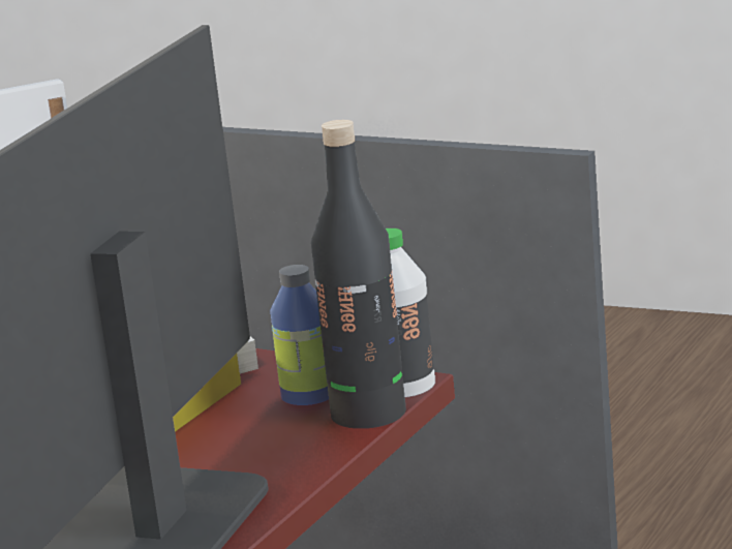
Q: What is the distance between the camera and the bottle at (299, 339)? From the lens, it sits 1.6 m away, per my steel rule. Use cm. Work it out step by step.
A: Depth = 160.0 cm, as given
So the depth is 160.0 cm.
